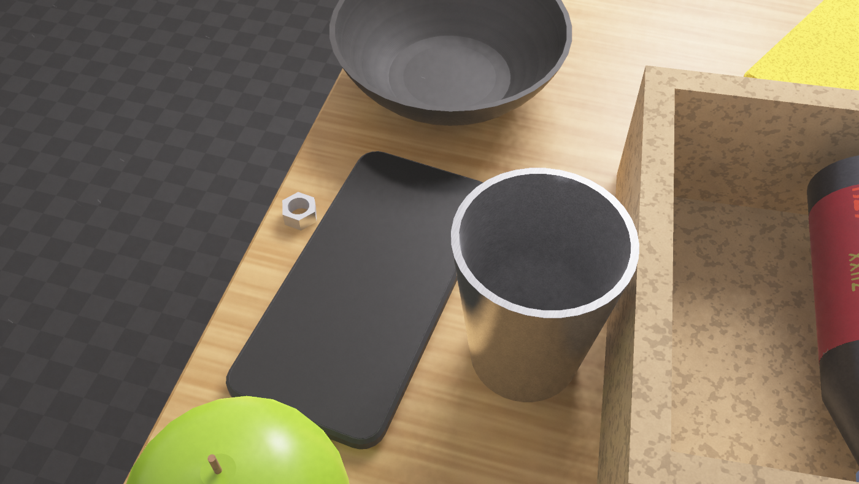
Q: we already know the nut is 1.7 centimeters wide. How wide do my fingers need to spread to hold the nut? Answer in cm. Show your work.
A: Real size: about 1.7 cm (your figure)
No estimate is needed, so the answer is 1.7 cm.
